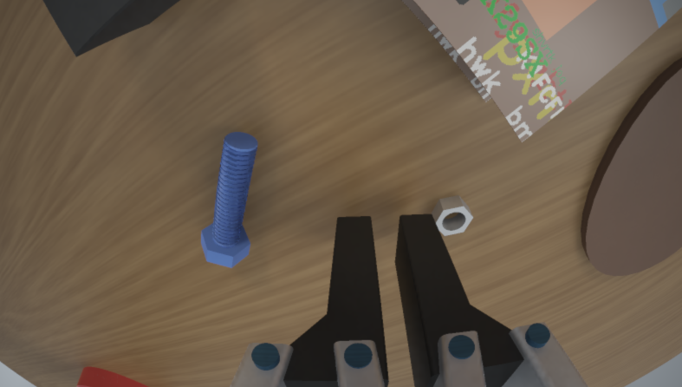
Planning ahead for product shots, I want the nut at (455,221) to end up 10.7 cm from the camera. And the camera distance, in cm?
9.3 cm
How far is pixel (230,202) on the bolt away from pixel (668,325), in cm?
32.5 cm
